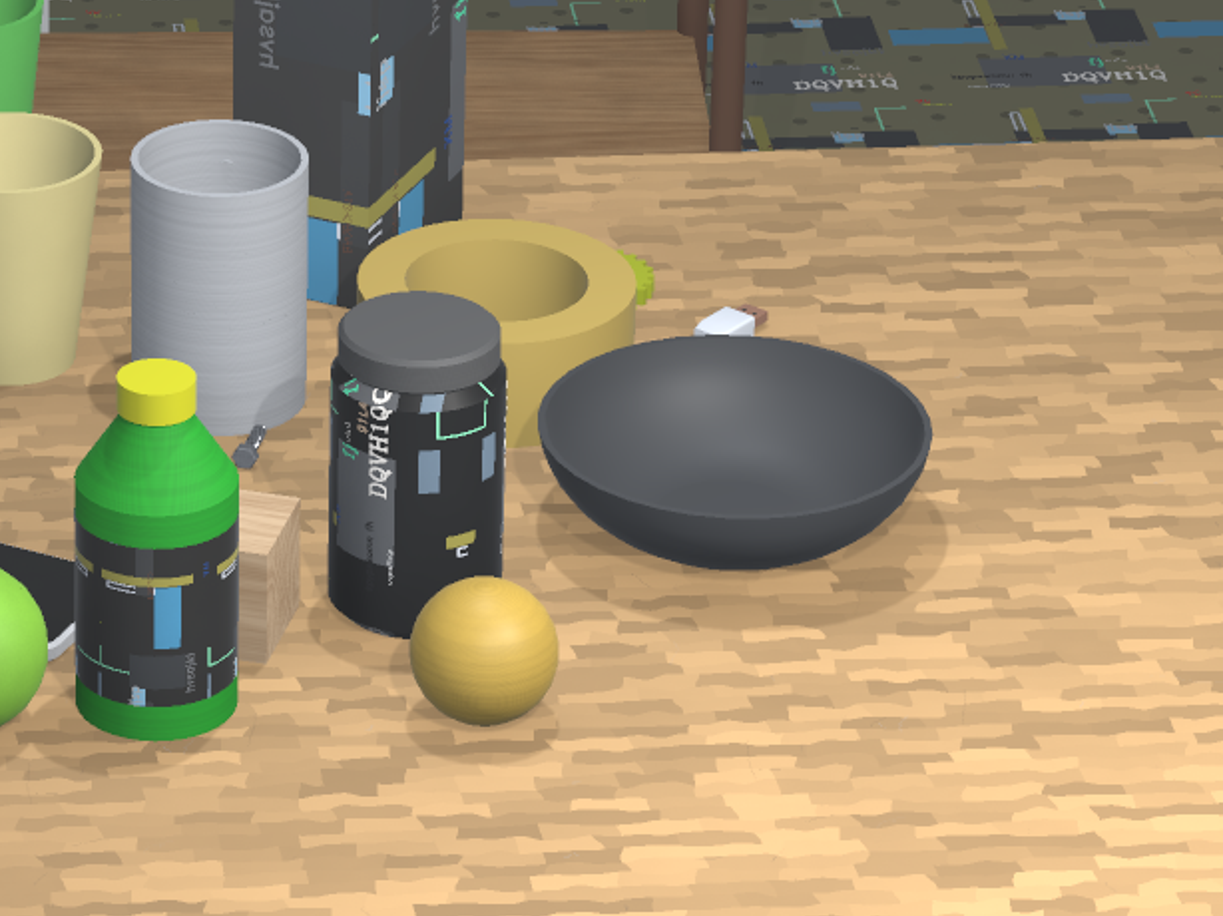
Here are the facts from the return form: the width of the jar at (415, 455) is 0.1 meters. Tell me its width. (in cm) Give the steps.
Actual size = 10.0 cm, as given
No estimate is needed, so the answer is 10.0 cm.
